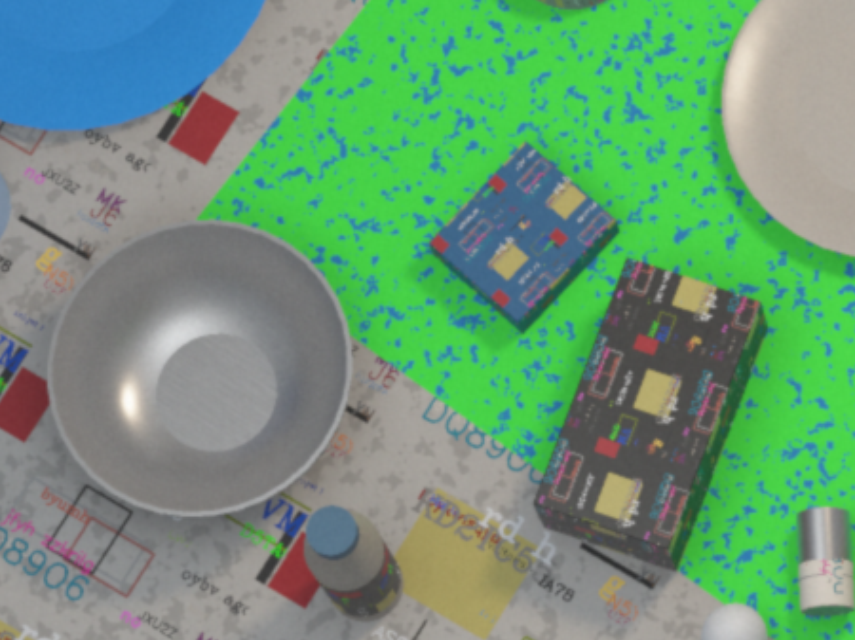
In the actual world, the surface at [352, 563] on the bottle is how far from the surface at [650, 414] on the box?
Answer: 0.21 m
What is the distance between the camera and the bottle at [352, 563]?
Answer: 3.34 m
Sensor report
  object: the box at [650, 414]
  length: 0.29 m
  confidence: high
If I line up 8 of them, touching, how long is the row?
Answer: 2.32 m
